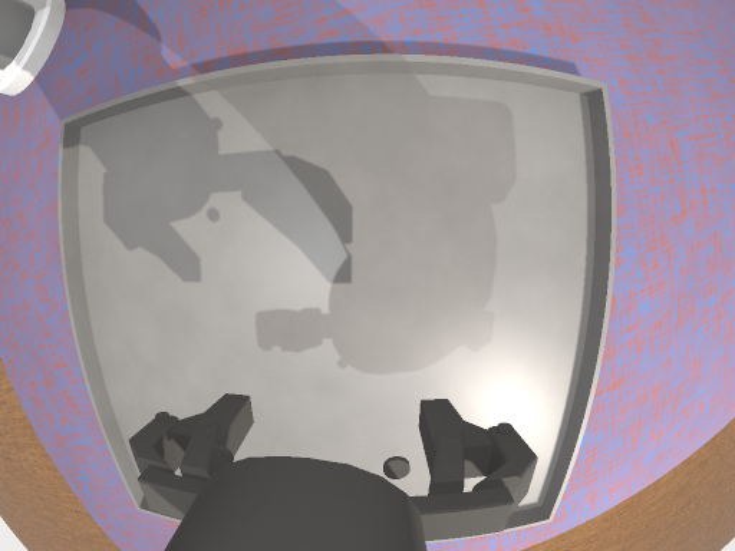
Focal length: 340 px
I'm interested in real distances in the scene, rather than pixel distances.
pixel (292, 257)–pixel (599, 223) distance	6.1 inches
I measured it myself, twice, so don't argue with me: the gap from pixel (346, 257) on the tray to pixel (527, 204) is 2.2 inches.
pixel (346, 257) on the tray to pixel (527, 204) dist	2.2 inches
